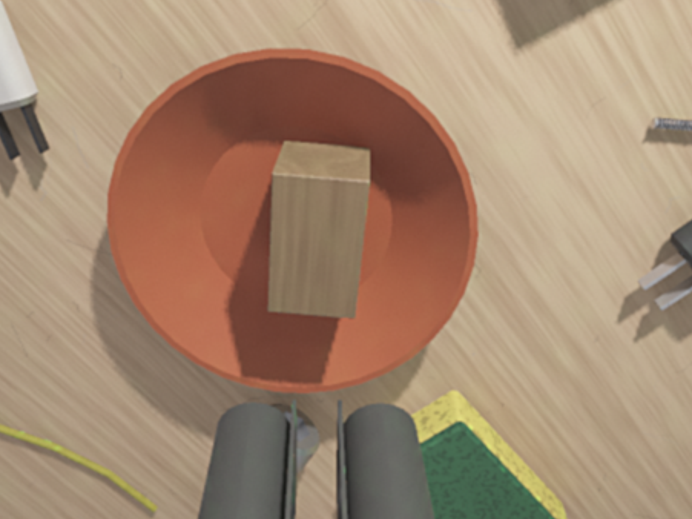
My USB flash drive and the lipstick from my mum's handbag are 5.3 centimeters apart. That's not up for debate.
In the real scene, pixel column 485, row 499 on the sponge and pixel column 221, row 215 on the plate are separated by 17.4 centimeters, point to point.
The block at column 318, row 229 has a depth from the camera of 22.6 centimeters.
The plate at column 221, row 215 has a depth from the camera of 26.9 centimeters.
